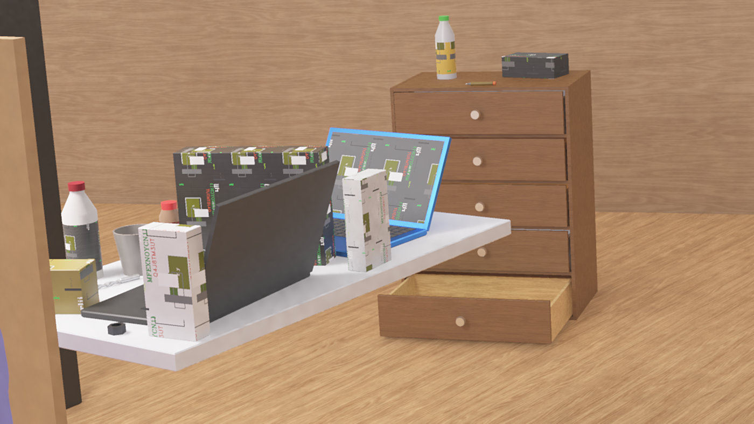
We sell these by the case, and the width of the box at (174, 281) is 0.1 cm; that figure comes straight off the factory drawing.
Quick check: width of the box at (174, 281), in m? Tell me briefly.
It looks closer to 0.1 meters, so I'd double-check that 0.1 cm.
